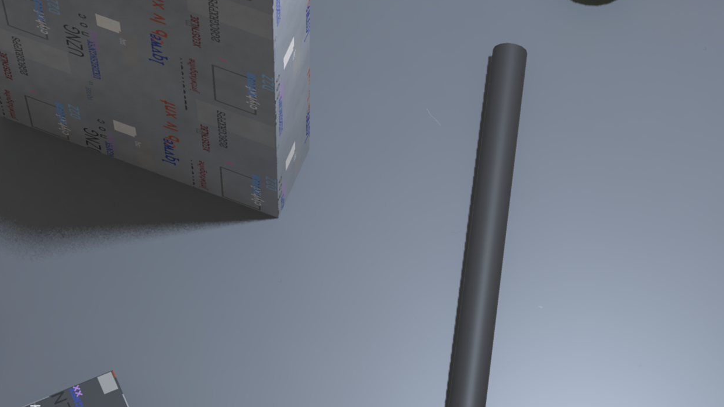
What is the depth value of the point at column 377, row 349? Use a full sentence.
The camera is separated from the point at column 377, row 349 by 1.59 m.
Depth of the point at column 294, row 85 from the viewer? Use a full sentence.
The point at column 294, row 85 sits 1.51 m from the camera.
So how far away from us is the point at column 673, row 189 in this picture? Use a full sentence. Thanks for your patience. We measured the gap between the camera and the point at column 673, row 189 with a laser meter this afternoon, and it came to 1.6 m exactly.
The camera sees the point at column 673, row 189 at a depth of 1.6 m.
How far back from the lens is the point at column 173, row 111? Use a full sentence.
The point at column 173, row 111 has a depth from the camera of 1.5 m.
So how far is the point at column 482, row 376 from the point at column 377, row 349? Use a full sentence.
In the real scene, the point at column 482, row 376 and the point at column 377, row 349 are separated by 0.08 m, point to point.
